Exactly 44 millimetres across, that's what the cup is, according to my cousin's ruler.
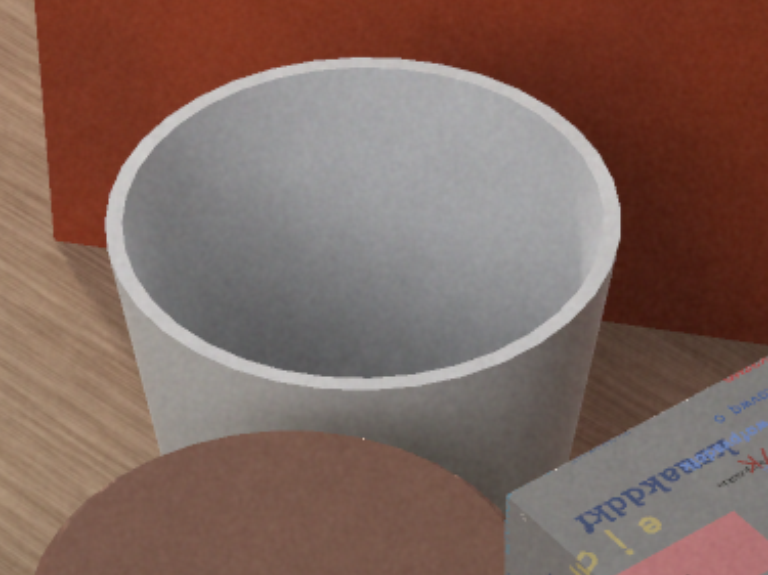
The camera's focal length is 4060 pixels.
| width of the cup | 44 millimetres |
